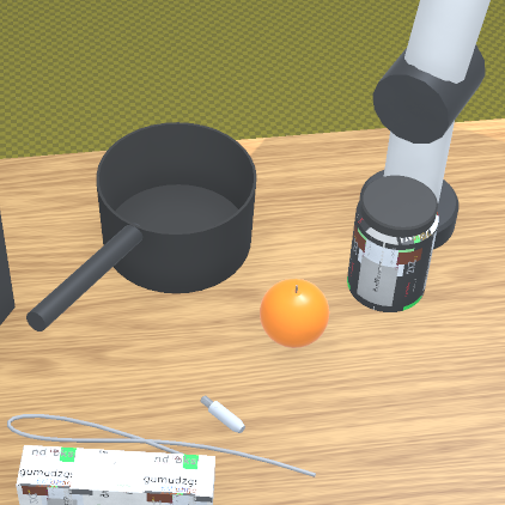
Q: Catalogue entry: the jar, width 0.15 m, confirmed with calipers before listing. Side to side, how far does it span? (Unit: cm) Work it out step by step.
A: Actual size = 15.0 cm (given)
There's nothing to calculate: the width is 15.0 cm.
